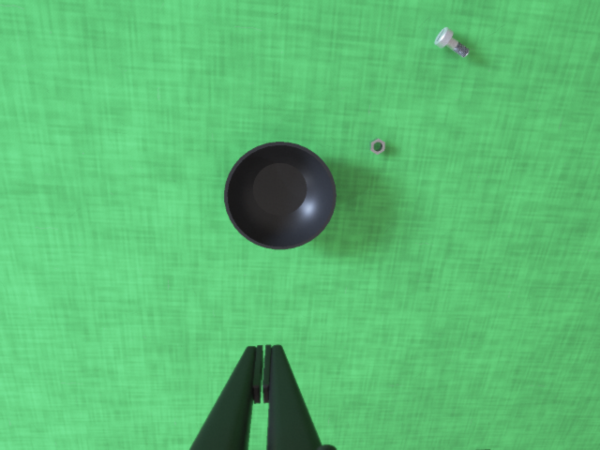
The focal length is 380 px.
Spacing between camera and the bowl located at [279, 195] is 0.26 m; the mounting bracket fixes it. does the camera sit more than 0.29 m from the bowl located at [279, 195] No.
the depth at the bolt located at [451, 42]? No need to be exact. 0.23 m.
